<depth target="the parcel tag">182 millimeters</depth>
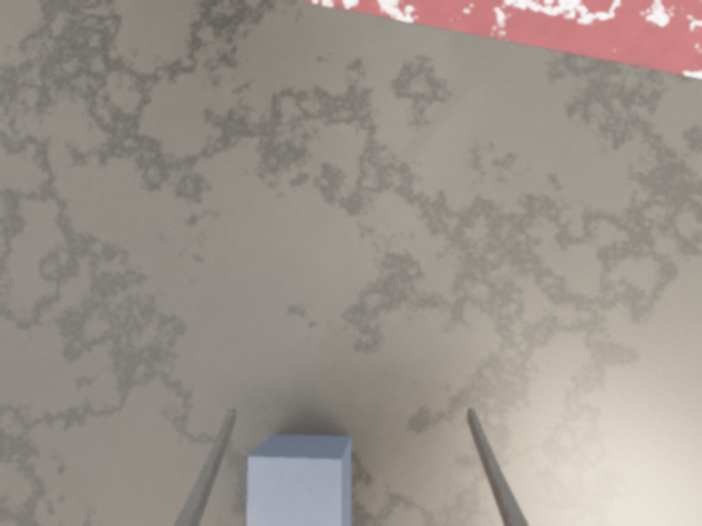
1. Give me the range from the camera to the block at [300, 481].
178 millimeters.
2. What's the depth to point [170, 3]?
240 millimeters.
